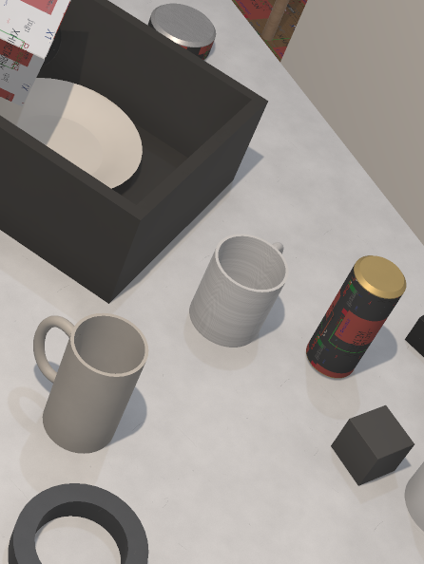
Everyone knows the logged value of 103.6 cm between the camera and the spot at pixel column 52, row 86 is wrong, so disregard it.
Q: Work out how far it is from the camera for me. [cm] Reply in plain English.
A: Maybe 129 cm.
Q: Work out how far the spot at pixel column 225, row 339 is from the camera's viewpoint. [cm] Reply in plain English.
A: Around 113.5 cm.
